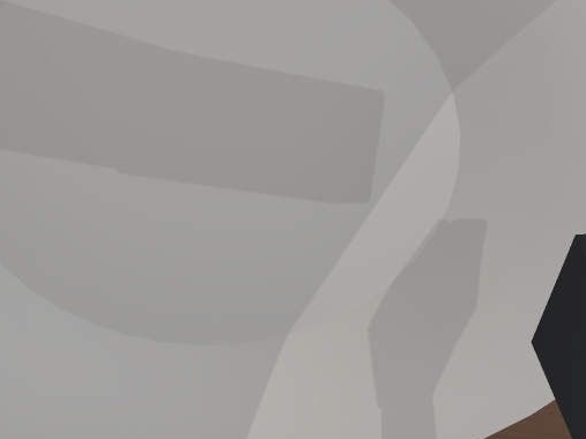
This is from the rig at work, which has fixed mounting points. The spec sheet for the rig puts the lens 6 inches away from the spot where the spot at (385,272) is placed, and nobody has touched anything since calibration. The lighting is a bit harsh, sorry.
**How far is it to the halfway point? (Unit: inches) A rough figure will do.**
That would be 3 inches.

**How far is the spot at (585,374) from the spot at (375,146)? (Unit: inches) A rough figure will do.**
I get 2 inches.

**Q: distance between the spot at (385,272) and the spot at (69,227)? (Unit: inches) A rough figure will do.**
It comes to 3 inches.

